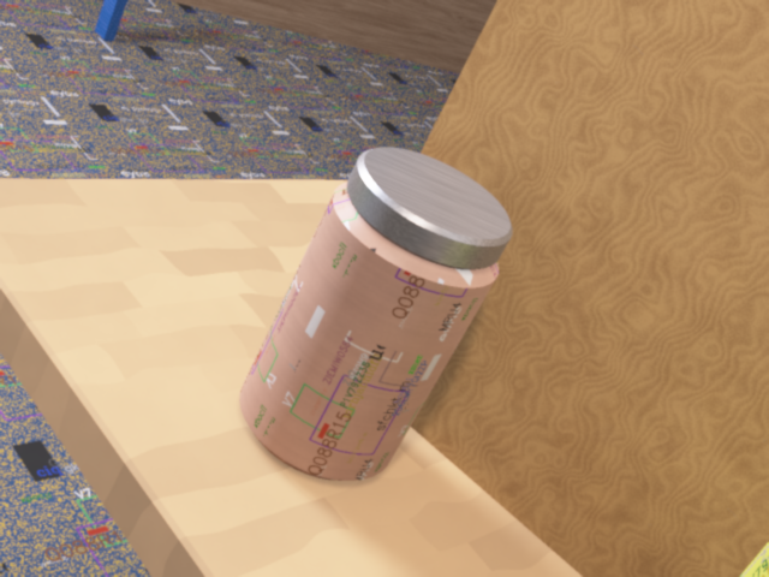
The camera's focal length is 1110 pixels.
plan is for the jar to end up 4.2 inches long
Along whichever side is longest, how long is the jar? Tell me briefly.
close to 5.7 inches
